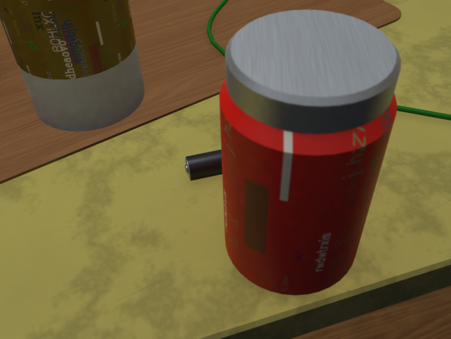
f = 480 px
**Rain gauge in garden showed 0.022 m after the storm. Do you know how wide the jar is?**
0.061 m

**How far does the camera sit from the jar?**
0.158 m

